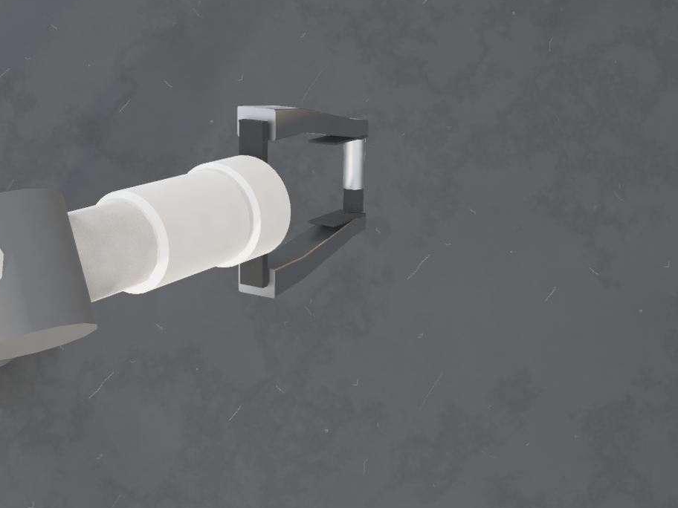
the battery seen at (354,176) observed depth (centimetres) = 72.2
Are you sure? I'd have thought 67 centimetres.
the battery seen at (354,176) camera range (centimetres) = 72.2
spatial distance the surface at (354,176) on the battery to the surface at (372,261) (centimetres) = 14.7
